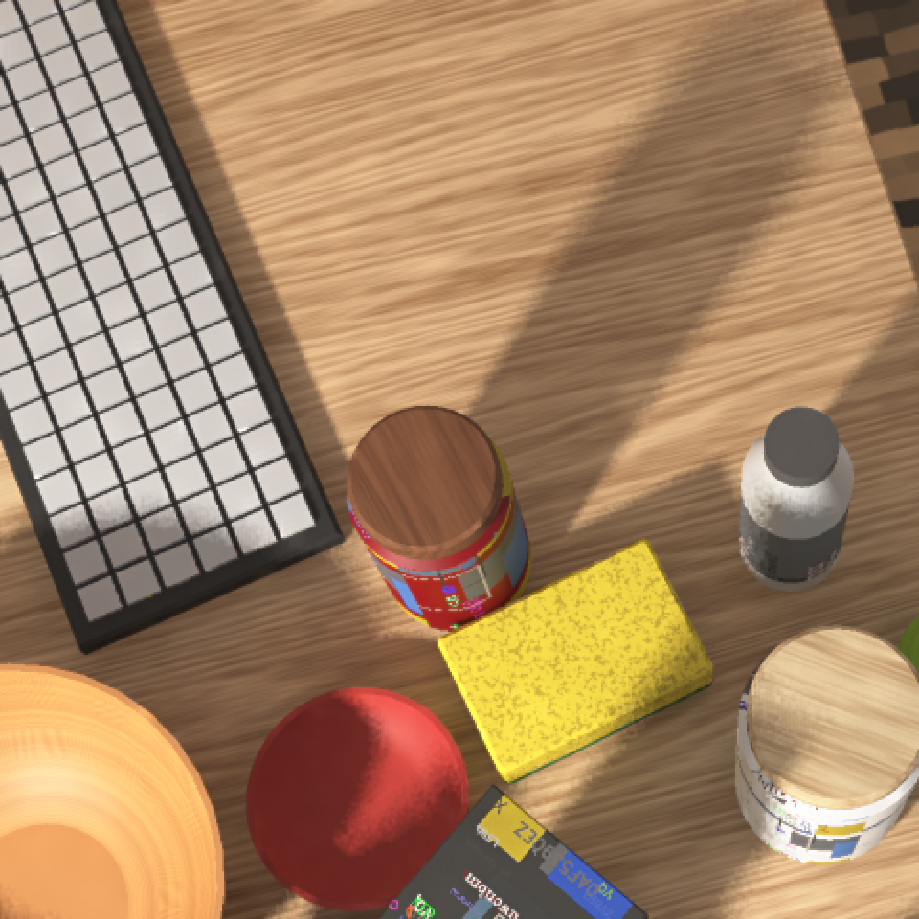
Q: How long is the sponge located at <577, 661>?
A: about 10.4 cm
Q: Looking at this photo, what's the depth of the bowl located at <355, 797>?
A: about 97.3 cm
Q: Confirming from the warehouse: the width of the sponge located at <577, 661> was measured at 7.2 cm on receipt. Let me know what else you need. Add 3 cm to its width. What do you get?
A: 10.2 cm
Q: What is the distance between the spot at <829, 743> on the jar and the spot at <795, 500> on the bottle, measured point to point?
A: about 11 cm
